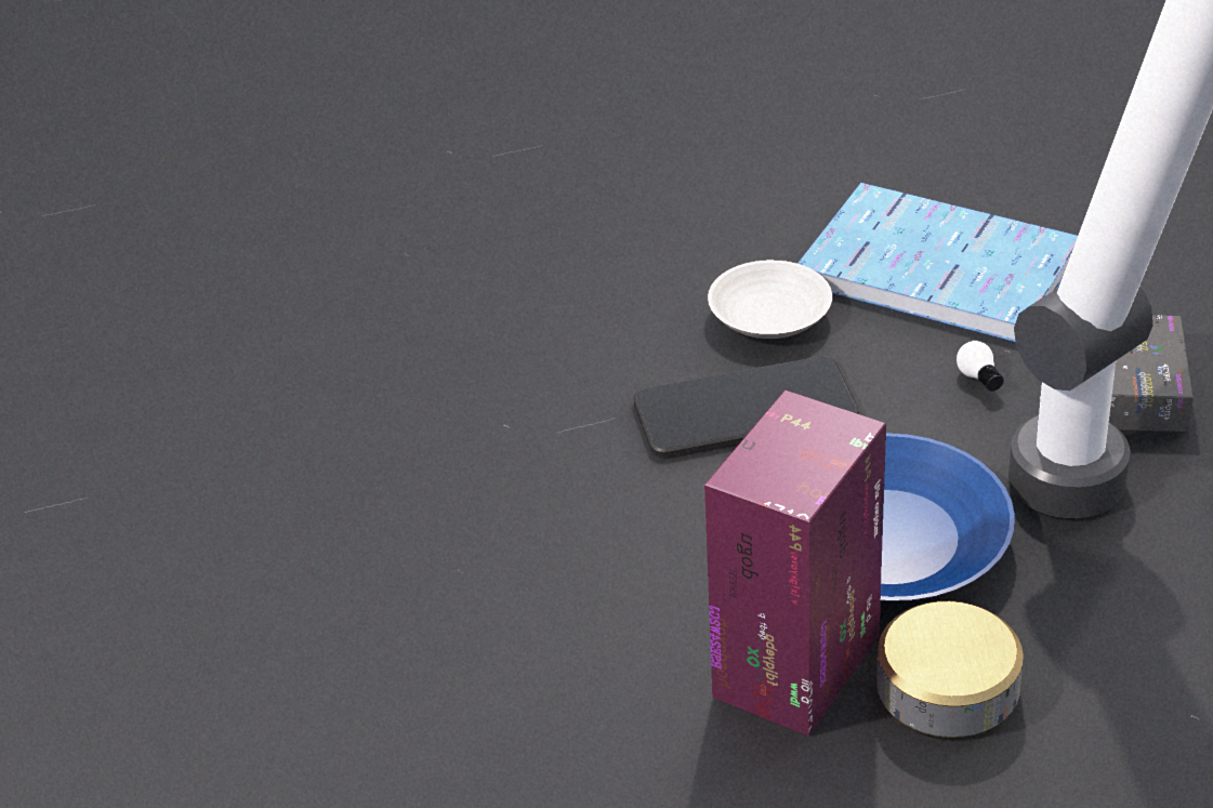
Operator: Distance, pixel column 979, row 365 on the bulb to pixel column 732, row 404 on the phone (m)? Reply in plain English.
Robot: My estimate is 0.17 m.
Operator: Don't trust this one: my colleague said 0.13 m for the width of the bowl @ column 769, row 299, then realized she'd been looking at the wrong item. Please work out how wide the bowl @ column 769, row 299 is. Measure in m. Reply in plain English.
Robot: I'd put it at 0.09 m.
